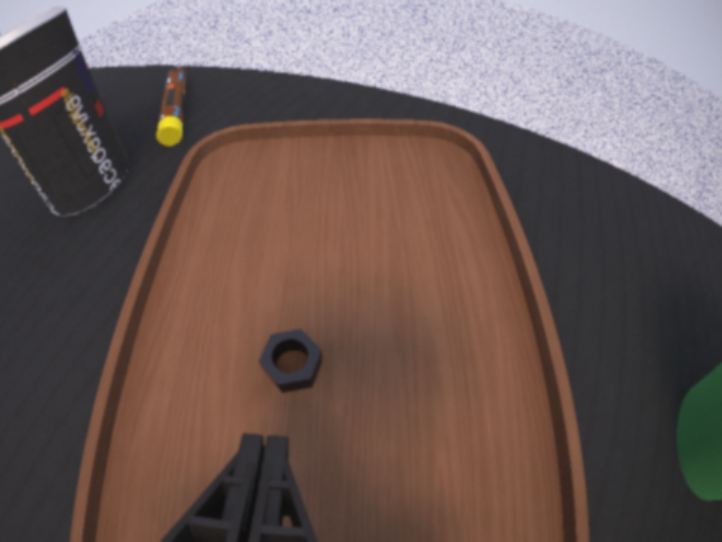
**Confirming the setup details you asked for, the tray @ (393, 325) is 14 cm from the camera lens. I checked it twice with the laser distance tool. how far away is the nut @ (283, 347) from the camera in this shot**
Approx. 12.7 cm

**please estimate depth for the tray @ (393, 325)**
14 cm

